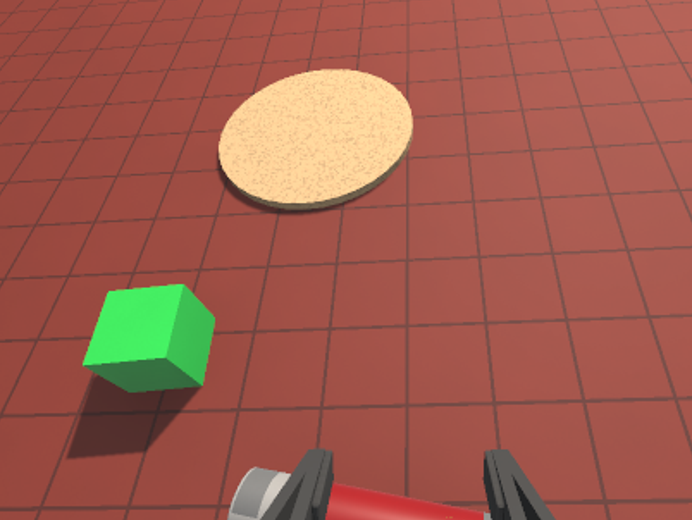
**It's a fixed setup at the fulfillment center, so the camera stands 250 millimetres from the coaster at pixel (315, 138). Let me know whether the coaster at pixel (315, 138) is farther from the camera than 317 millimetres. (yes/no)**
No

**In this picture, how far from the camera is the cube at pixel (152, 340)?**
173 millimetres

